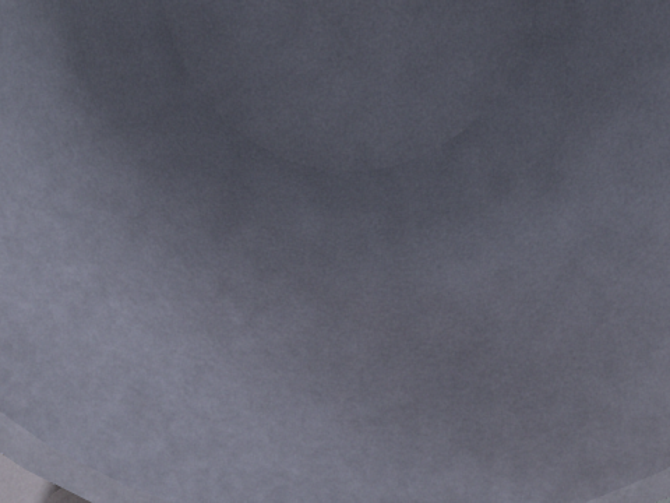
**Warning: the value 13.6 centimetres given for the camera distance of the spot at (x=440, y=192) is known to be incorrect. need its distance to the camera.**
The spot at (x=440, y=192) has a depth from the camera of 11 centimetres.

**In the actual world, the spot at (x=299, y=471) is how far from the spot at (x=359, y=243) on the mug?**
The direct distance between the spot at (x=359, y=243) on the mug and the spot at (x=299, y=471) works out to 4.9 centimetres.

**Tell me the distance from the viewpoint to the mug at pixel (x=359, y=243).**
Along the camera's viewing axis, the mug at pixel (x=359, y=243) is 9.8 centimetres out.

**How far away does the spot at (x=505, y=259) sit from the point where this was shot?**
The scene depth at the spot at (x=505, y=259) is 8.1 centimetres.

